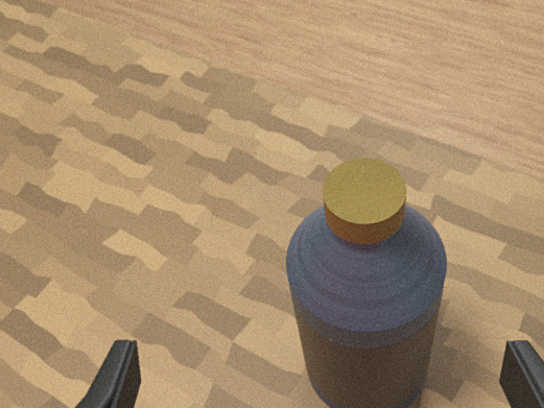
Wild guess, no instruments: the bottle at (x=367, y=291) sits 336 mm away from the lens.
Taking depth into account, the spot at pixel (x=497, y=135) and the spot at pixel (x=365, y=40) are 430 mm apart.
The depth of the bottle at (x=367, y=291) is 242 mm.
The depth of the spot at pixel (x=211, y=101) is 492 mm.
